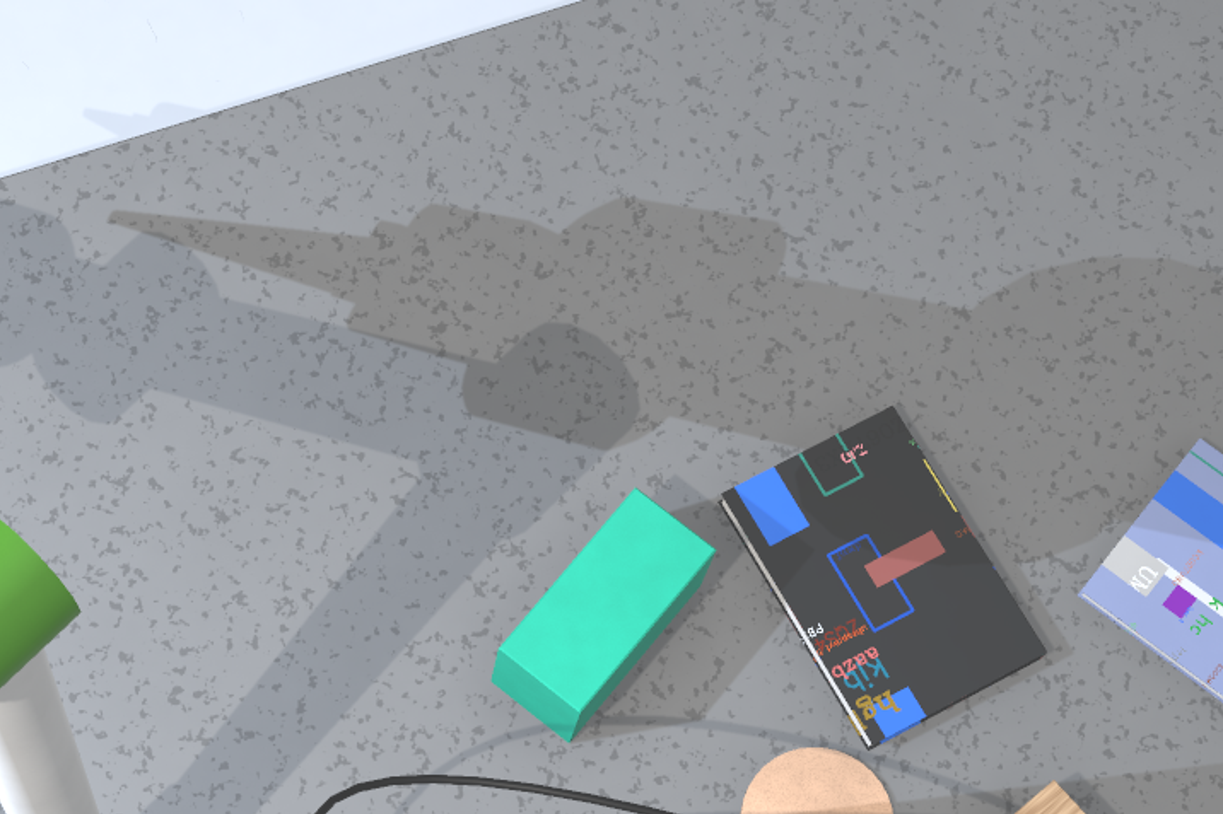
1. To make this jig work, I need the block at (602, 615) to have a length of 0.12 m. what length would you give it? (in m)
~0.14 m
